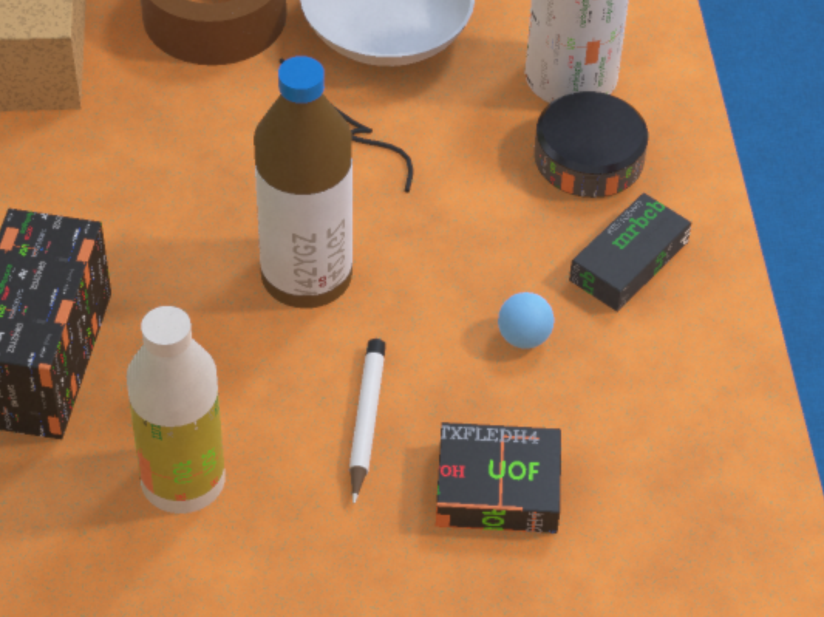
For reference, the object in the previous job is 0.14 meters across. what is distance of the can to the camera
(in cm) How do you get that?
Actual span ≈ 8.4 cm
Edge pixels: (535, 144), (646, 144)
Span in pixels = 646 − 535 = 111 px
Focal length ≈ 2170 px
Distance = focal length × actual span ÷ span in pixels = 2170 × 8.4 ÷ 111 = 164.2 cm
